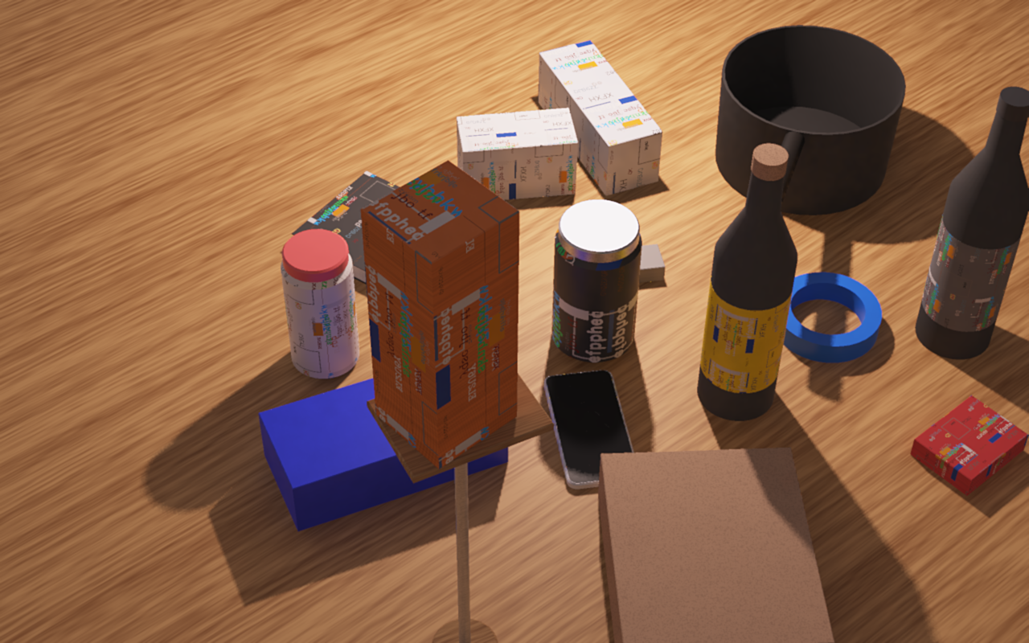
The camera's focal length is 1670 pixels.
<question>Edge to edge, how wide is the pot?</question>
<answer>About 0.19 meters across.</answer>
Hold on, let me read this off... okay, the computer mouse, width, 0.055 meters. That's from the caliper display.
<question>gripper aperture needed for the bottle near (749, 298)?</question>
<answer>It measures about 0.07 meters.</answer>
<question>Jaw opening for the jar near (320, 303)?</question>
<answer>Something like 0.07 meters.</answer>
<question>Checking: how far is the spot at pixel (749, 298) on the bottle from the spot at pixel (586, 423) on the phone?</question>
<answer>Roughly 0.21 meters in a straight line.</answer>
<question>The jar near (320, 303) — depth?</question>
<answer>About 1.58 meters from the camera.</answer>
